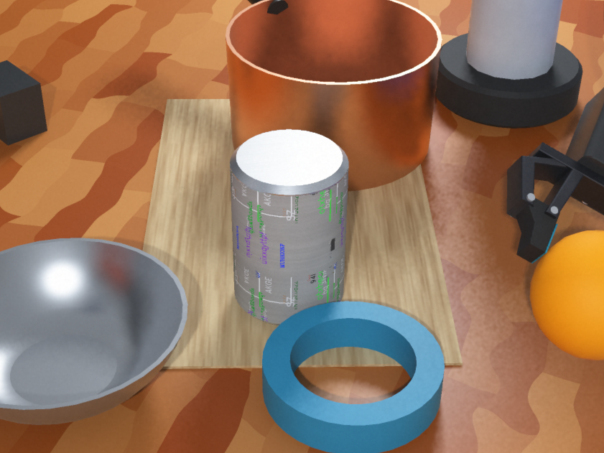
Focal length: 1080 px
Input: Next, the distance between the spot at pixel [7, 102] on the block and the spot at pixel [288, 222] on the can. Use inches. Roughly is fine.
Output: about 13in
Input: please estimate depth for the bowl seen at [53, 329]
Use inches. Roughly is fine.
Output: about 27in
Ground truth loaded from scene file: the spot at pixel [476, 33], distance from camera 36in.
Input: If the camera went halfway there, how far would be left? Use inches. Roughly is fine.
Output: 18in
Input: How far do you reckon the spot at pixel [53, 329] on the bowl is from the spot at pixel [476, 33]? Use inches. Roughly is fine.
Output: about 18in
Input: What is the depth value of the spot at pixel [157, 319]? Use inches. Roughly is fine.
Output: about 26in
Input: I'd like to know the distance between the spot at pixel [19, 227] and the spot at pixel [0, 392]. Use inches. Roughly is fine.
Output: about 7in
